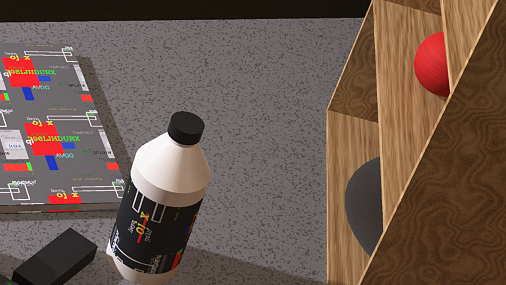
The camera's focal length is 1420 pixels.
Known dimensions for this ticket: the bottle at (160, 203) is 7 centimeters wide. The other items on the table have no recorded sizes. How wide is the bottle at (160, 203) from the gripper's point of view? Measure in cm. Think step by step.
Actual size = 7.0 cm, as given
Answer: 7.0 cm
